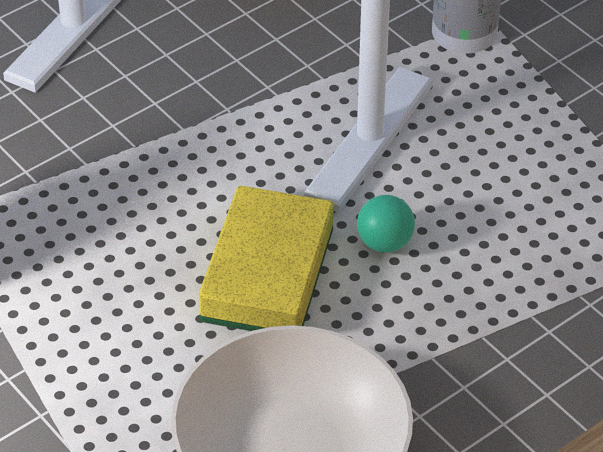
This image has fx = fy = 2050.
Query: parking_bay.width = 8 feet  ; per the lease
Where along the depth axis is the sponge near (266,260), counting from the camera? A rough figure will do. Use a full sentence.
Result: The sponge near (266,260) is at a depth of 5 feet.
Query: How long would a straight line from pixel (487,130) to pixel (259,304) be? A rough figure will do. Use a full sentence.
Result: The direct distance between pixel (487,130) and pixel (259,304) works out to 1 foot.
